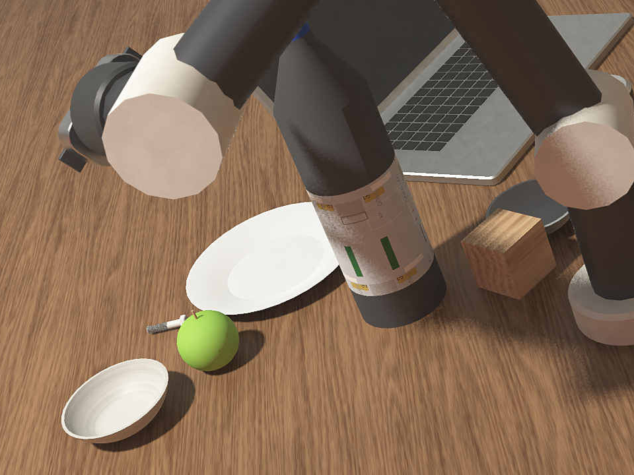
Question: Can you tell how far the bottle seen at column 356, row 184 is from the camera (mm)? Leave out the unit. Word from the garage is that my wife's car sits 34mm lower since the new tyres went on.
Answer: 1127

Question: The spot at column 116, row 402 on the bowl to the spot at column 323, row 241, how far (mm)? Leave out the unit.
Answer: 281

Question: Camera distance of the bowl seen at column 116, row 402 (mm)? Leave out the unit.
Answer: 1270

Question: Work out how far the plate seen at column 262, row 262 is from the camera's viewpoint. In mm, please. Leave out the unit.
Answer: 1392

